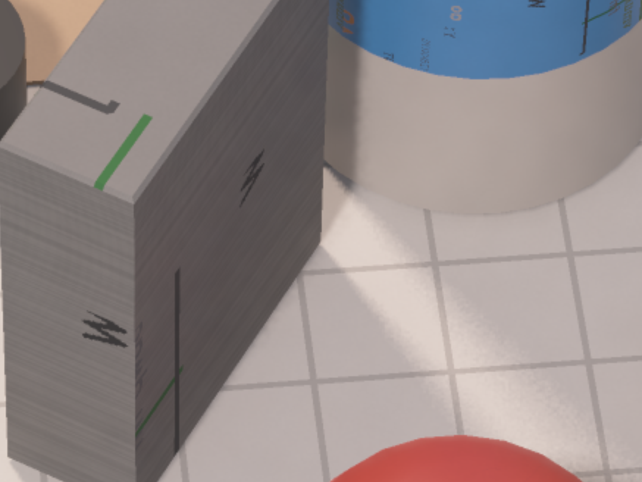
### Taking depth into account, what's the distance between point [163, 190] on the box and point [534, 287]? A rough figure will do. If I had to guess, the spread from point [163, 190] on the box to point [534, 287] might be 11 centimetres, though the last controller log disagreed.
About 12 centimetres

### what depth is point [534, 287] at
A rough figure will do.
About 112 centimetres

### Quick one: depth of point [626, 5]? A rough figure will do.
About 110 centimetres

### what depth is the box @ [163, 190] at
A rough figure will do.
About 102 centimetres

